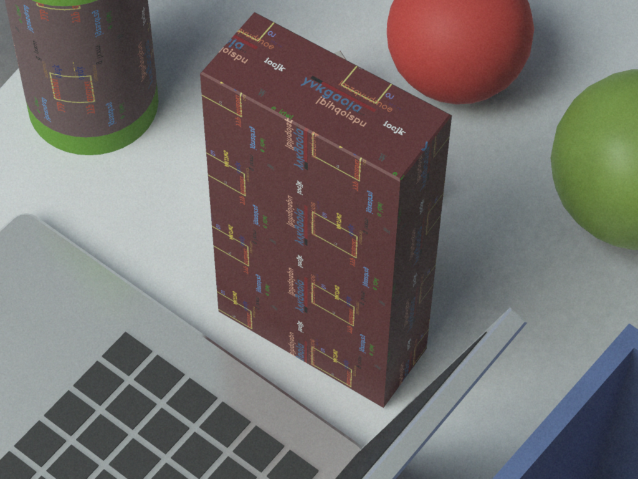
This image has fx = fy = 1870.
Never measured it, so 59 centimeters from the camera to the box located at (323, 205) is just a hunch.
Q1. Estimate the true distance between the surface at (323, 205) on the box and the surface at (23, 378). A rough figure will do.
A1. ~18 centimeters

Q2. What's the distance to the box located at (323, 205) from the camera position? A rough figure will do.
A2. ~73 centimeters

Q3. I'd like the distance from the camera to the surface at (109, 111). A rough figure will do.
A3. ~89 centimeters

